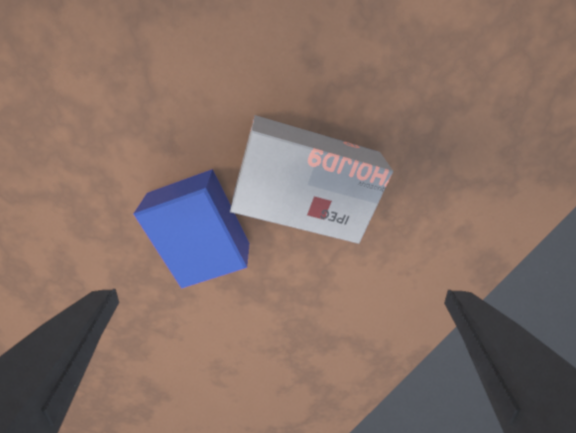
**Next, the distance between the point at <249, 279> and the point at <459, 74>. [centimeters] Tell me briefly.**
I get 18 centimeters.

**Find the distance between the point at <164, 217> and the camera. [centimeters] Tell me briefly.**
21 centimeters from the camera.

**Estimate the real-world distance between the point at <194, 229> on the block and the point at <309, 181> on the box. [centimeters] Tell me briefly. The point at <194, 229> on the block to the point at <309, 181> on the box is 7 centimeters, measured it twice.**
No need to estimate: it's 7 centimeters.

